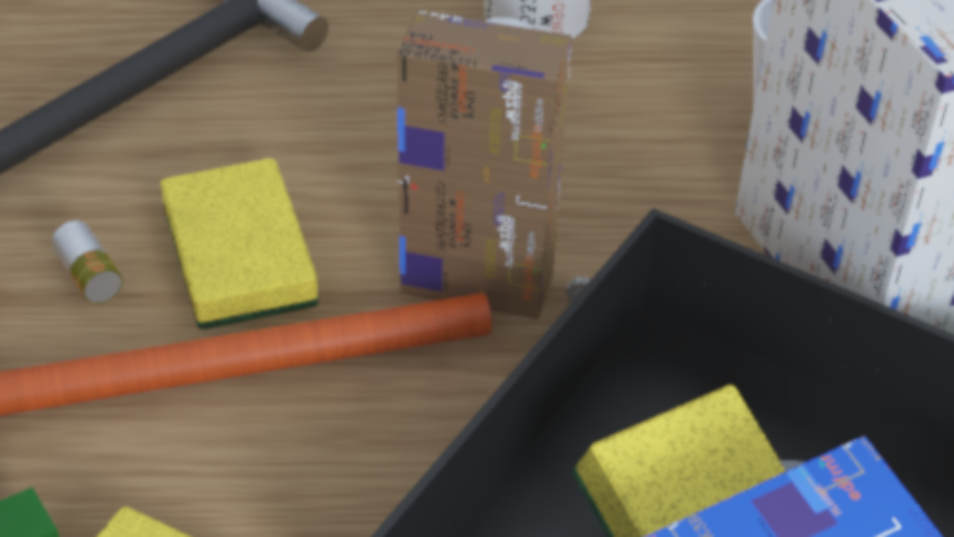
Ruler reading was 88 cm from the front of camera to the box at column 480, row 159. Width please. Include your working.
Depth = 88.0 cm (from the question)
Edges: (398, 159), (560, 171)
Apparent span = sqrt((560 - 398)^2 + (171 - 159)^2) = 162 px
Focal length ≈ 1750 px
True span = depth * apparent span / focal length = 88.0 * 162 / 1750 = 8.1 cm
